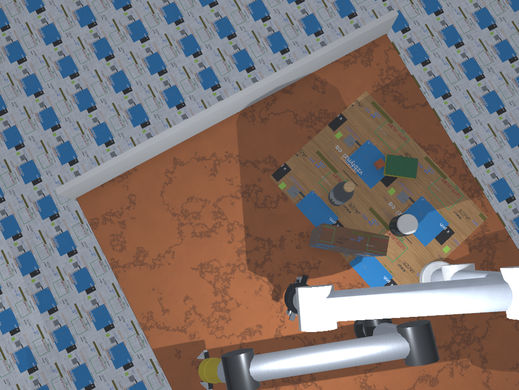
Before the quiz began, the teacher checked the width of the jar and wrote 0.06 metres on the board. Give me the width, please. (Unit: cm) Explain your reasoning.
Real size ≈ 6.0 cm, as given
So the width is 6.0 cm.
